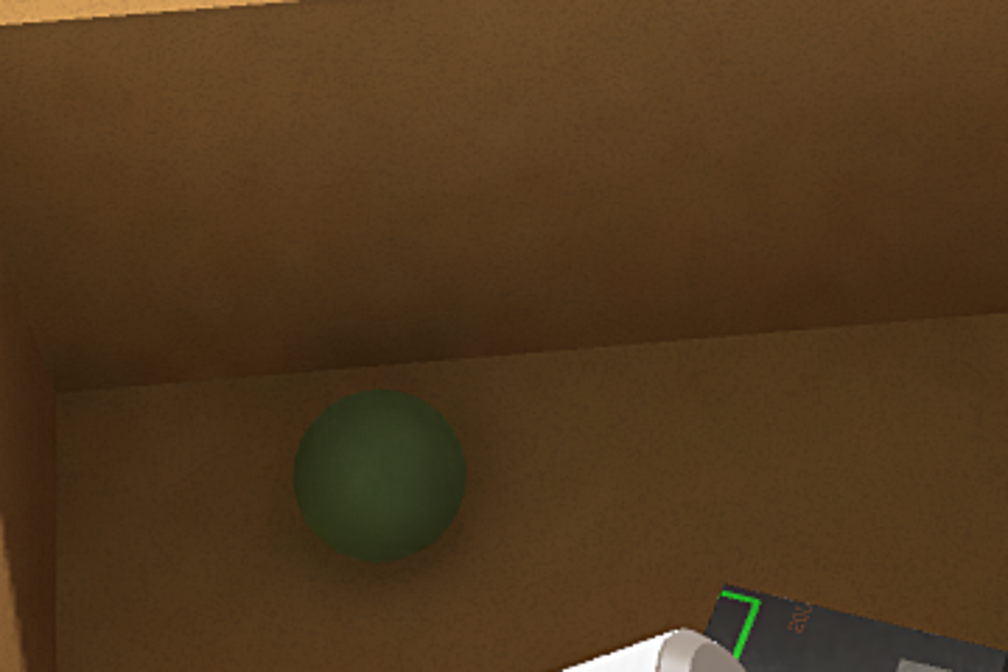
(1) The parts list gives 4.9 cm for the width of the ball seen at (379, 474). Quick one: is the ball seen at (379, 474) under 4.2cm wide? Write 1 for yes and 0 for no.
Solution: 0
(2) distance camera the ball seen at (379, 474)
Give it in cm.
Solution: 112.3cm
